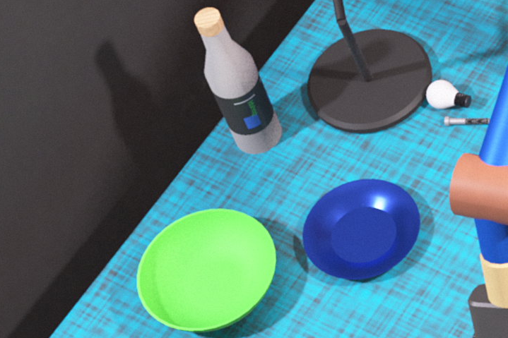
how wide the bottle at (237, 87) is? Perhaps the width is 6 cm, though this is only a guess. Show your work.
Depth ≈ 230.6 cm
Edge pixels: (212, 90), (257, 70)
Apparent size = √((257 - 212)² + (90 - 70)²) = 49 px
Focal length ≈ 1930 px
Physical size = depth · apparent size / focal length = 230.6 · 49 / 1930 = 5.9 cm
